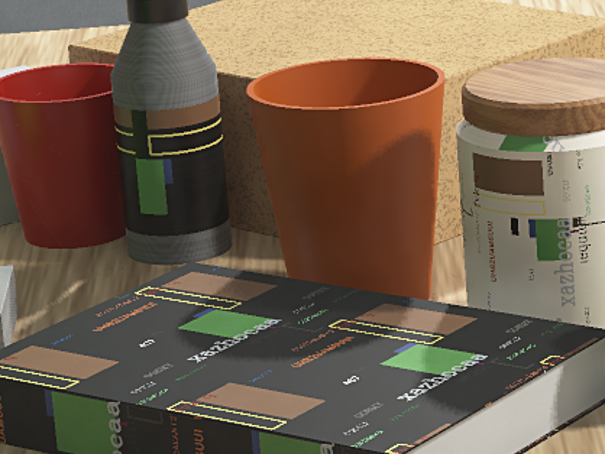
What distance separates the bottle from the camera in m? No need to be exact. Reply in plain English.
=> About 1.5 m from the camera.
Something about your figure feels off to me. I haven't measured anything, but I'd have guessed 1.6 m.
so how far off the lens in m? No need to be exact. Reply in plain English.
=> 1.5 m or so.
